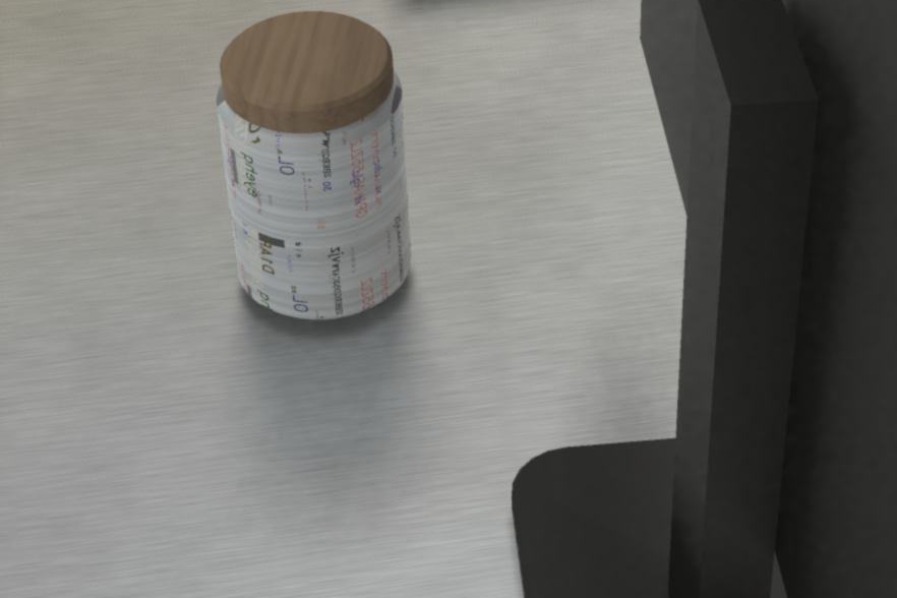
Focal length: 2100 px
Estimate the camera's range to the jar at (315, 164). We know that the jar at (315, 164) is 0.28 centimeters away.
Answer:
That 0.28 centimeters doesn't fit this picture. I'd estimate 88 centimeters.
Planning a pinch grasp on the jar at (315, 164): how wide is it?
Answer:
7.8 centimeters.
